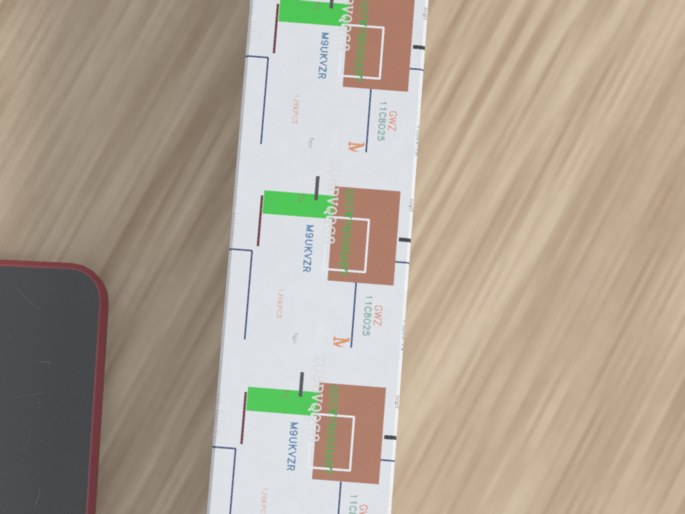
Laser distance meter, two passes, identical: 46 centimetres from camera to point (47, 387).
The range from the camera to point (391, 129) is 44 centimetres.
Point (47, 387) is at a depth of 46 centimetres.
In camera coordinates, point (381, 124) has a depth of 44 centimetres.
